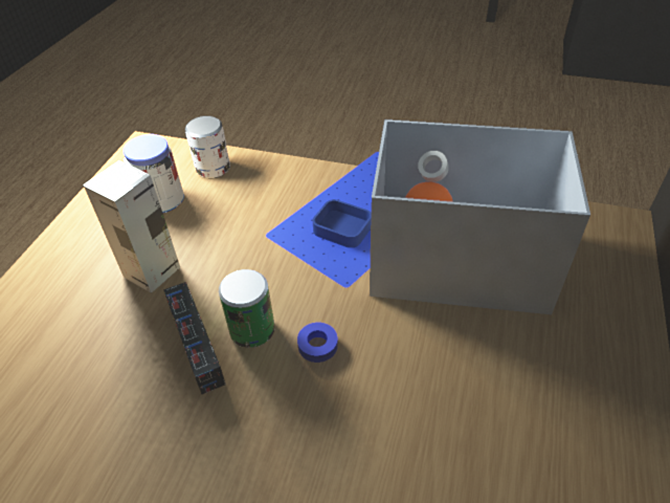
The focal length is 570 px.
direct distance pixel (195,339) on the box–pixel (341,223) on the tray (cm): 37.4
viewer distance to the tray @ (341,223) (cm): 110.2
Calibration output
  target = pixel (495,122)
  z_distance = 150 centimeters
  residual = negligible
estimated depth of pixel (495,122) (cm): 150
